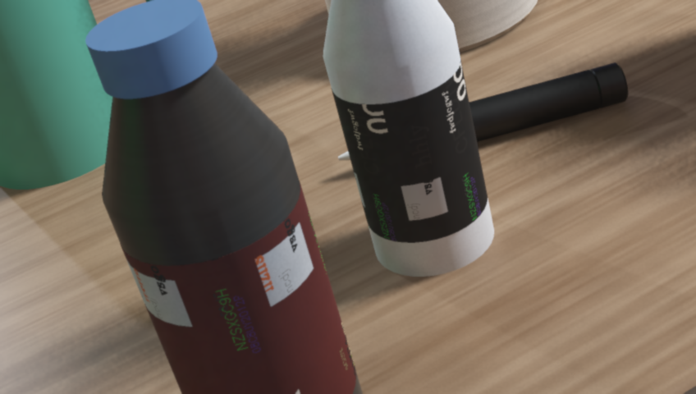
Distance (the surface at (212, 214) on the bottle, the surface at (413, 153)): 11 centimeters
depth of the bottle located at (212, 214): 28 centimeters
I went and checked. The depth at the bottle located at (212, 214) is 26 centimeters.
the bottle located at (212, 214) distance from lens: 26 centimeters
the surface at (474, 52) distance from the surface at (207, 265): 27 centimeters
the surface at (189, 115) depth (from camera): 26 centimeters
